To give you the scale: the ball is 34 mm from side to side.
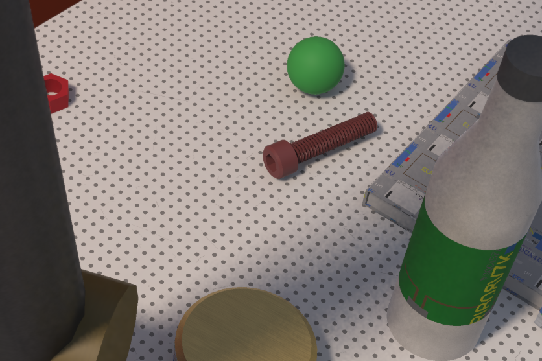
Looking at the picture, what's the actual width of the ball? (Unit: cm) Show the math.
True size ≈ 3.4 cm (given)
So the width is 3.4 cm.
